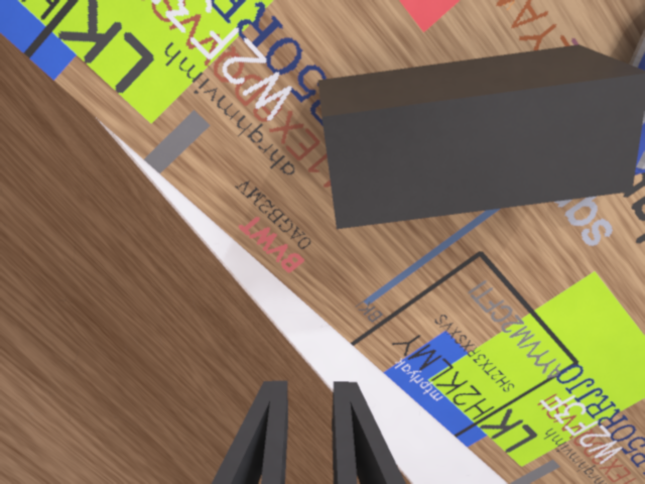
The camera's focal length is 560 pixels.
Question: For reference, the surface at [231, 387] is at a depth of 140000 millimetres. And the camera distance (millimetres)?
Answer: I think there's been a mix-up: it looks like 821 millimetres, not 140000 millimetres.

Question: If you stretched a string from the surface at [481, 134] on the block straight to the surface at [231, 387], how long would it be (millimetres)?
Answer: 721 millimetres.

